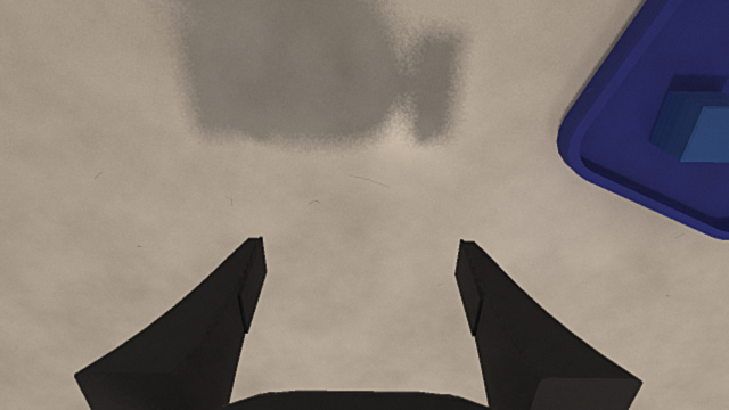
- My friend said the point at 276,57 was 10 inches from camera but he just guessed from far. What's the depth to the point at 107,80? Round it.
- approx. 8 inches
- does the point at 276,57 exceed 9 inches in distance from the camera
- no
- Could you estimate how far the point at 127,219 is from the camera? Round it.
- approx. 10 inches
